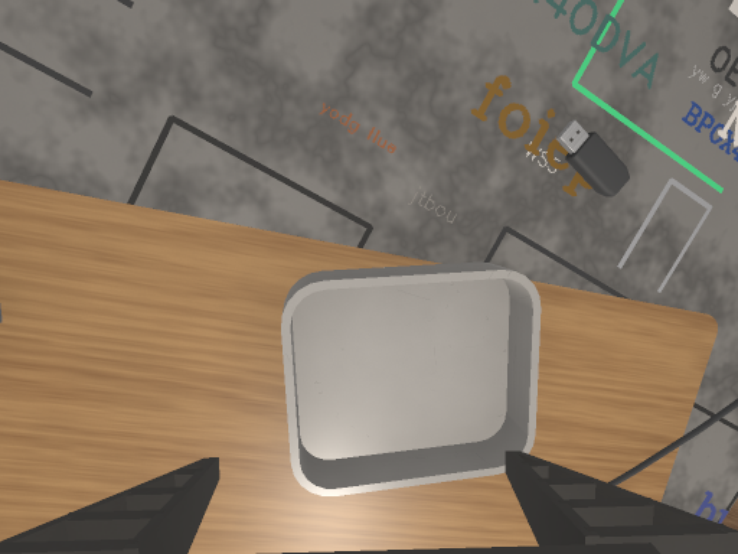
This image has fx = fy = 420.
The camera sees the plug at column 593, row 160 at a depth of 22.2 cm.
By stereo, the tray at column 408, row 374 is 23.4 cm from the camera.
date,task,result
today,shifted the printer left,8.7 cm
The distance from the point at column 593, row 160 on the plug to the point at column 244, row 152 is 18 cm.
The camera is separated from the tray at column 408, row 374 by 23.4 cm.
